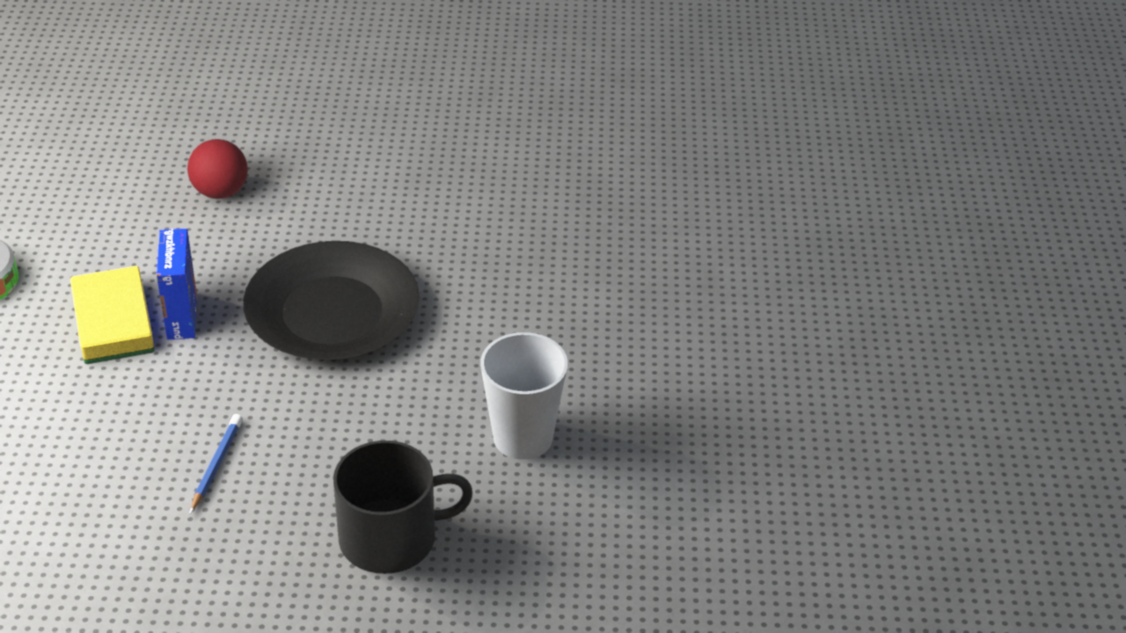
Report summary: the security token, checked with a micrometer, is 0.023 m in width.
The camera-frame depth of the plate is 2.02 m.
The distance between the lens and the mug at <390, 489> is 1.81 m.
